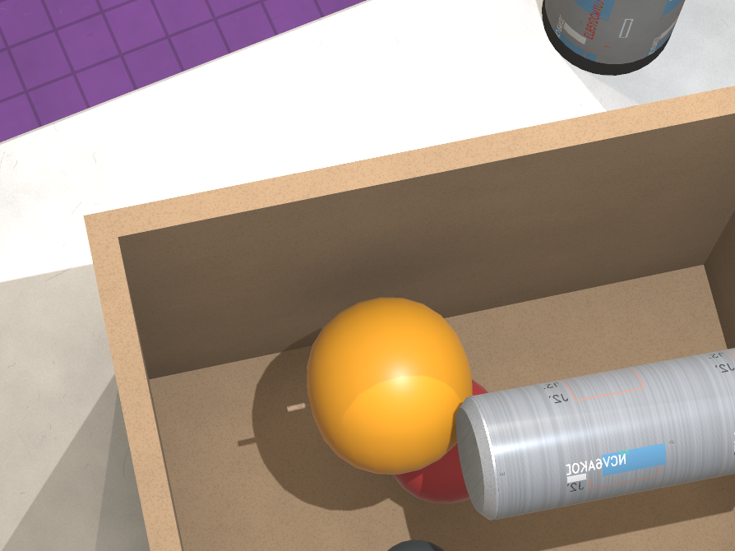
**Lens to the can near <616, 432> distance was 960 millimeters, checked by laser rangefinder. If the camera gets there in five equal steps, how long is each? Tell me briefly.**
Going by the figure you gave, it's 192 millimeters.

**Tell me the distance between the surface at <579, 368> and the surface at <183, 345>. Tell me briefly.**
Straight line: 194 millimeters.

